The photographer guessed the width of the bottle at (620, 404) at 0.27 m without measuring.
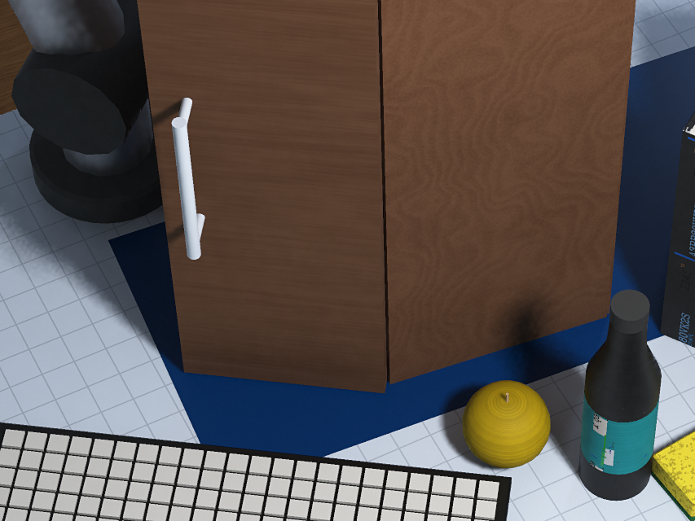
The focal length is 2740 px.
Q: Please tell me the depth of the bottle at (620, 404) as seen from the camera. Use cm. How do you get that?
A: True size: about 5.8 cm
Opposite edges: (584, 391), (658, 398)
Apparent size = sqrt((658 - 584)^2 + (398 - 391)^2) = 74 px
Distance = focal length * true size / apparent size = 2740 * 5.8 / 74 = 214.8 cm
